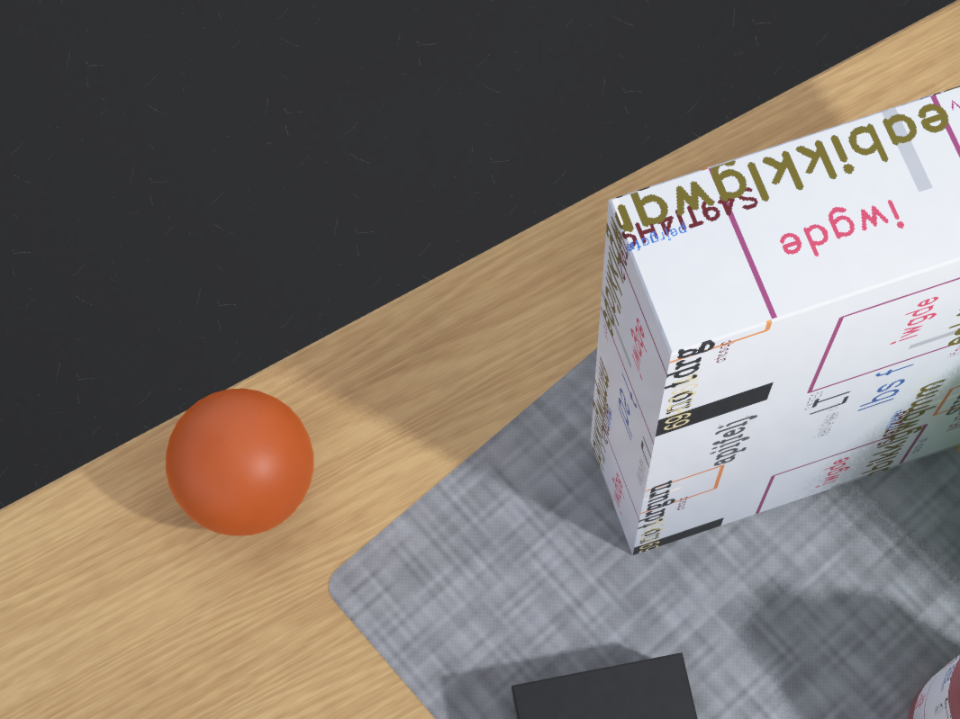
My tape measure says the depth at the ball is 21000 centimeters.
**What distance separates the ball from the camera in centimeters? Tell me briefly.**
That 21000 centimeters doesn't fit this picture. I'd estimate 78 centimeters.

